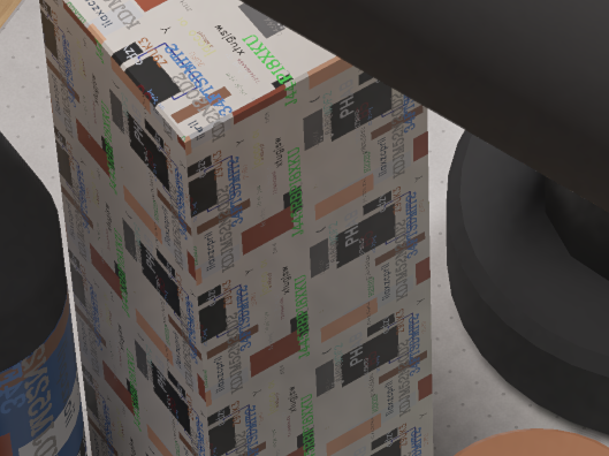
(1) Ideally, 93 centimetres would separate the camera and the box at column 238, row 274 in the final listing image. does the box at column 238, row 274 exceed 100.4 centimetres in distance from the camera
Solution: yes
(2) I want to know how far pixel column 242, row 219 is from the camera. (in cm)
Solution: 116.8 centimetres
